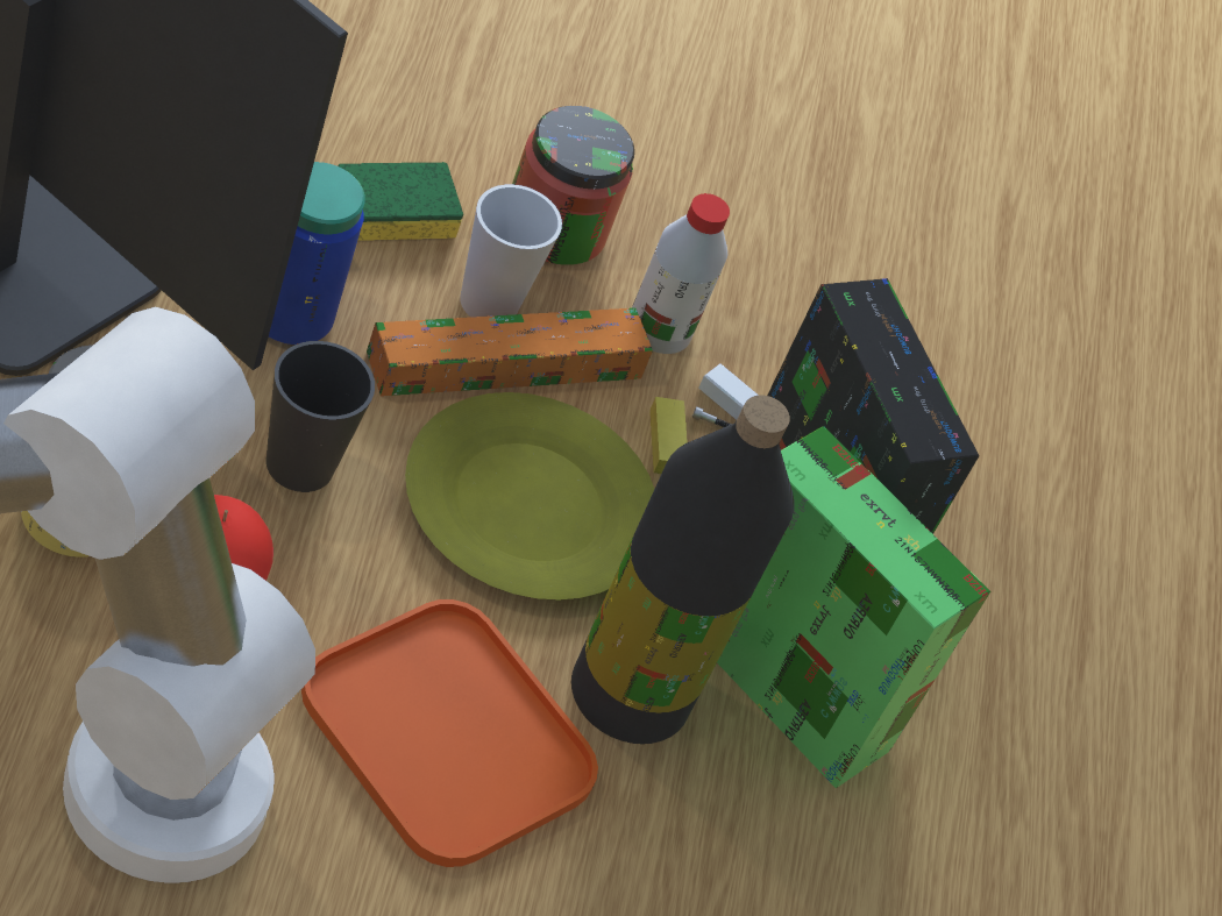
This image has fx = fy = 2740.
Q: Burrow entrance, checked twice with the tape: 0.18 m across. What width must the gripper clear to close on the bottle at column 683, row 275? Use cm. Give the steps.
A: Distance ≈ 209.3 cm
Edges: (652, 259), (714, 286)
Size in pixels = √((714 - 652)² + (286 - 259)²) = 68 px
Physical size = distance × size in pixels / focal length = 209.3 × 68 / 2740 = 5.2 cm
